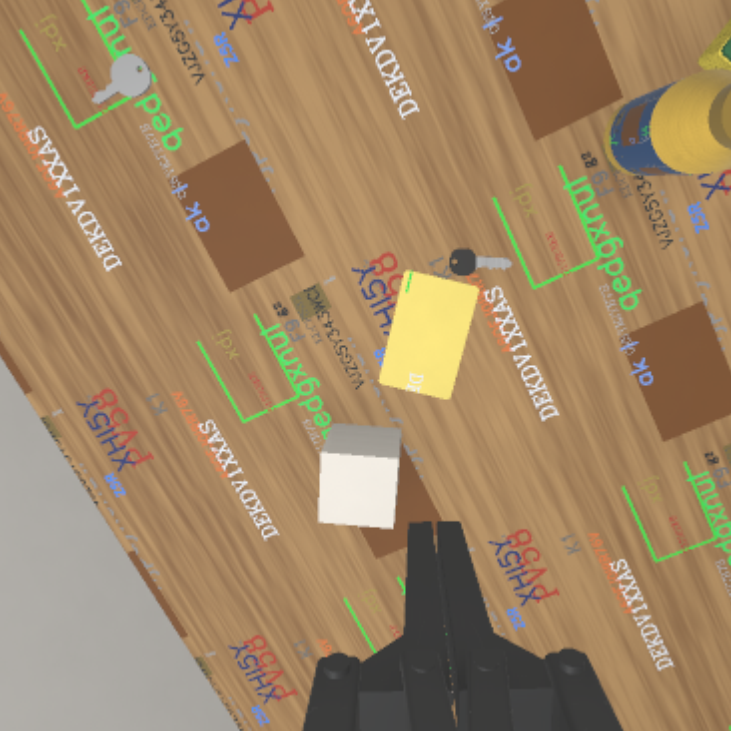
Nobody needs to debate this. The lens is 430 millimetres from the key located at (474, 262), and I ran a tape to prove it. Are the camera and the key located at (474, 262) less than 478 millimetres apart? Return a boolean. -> true
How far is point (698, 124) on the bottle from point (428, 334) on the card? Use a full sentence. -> In the real scene, point (698, 124) on the bottle and point (428, 334) on the card are separated by 226 millimetres, point to point.
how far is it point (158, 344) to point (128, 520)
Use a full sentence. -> Taking depth into account, point (158, 344) and point (128, 520) are 154 millimetres apart.
